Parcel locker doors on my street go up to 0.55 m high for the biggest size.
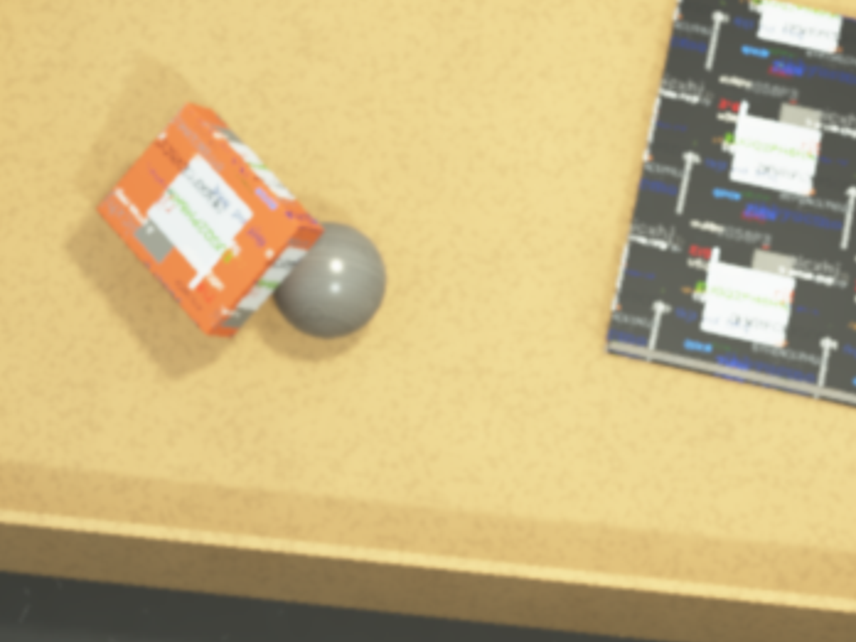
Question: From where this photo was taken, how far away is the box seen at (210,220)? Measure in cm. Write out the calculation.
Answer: Physical size: about 9.1 cm
Endpoints: (146, 154), (271, 289)
Apparent size = sqrt((271 - 146)^2 + (289 - 154)^2) = 184 px
Focal length: about 2740 px
Distance = focal length * physical size / apparent size = 2740 * 9.1 / 184 = 135.5 cm
